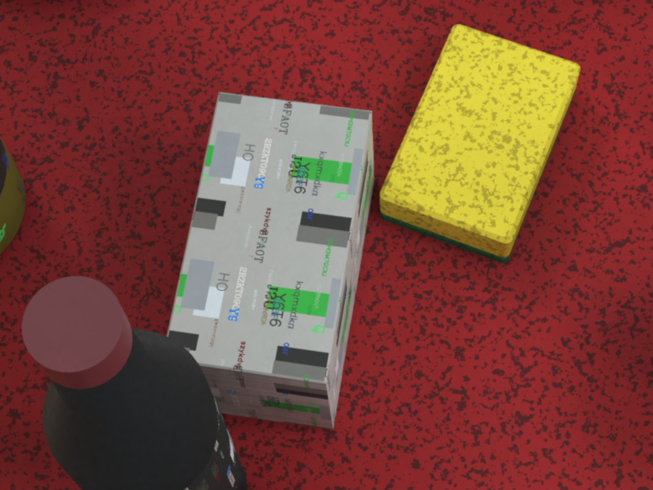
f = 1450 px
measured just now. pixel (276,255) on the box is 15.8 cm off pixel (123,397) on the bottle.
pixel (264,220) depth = 60.9 cm.
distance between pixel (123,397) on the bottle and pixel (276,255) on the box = 15.8 cm.
